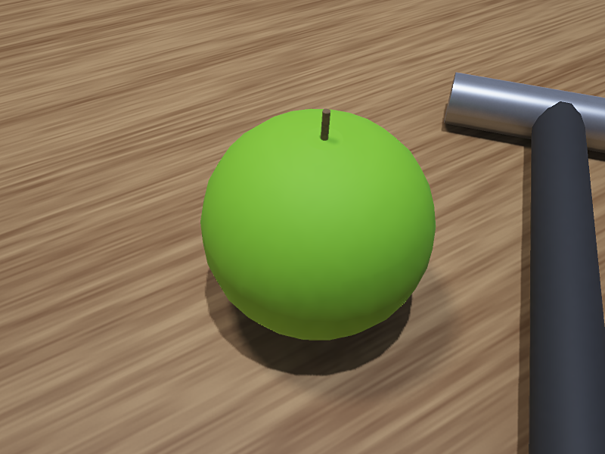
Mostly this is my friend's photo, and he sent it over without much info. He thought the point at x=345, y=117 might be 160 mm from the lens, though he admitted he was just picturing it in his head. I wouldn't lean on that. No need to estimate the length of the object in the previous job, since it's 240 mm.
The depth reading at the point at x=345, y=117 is 201 mm.
